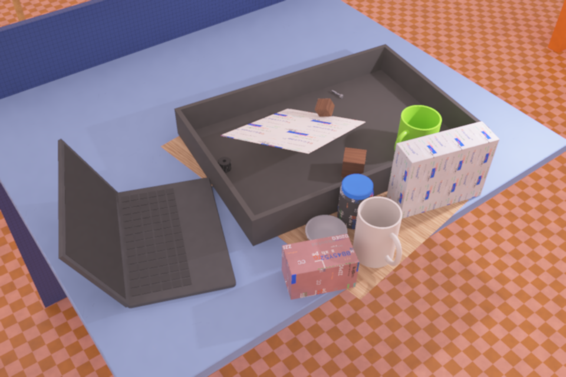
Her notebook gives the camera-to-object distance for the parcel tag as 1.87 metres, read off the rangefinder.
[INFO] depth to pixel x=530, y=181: 2.58 metres.
